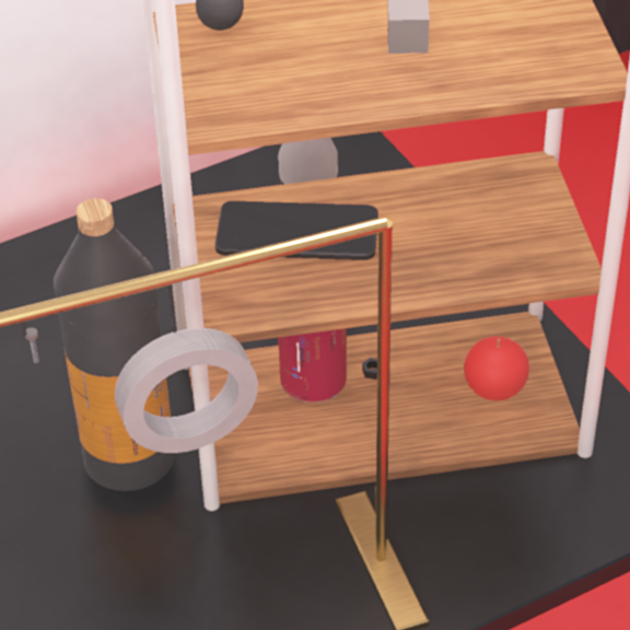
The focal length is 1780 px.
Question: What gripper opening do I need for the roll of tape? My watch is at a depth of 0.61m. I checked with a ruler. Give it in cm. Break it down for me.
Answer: Depth ≈ 133.8 cm
Edge pixels: (122, 421), (247, 359)
Apparent span = √((247 − 122)² + (421 − 359)²) = 140 px
True span = depth × apparent span ÷ focal length = 133.8 × 140 ÷ 1780 = 10.5 cm
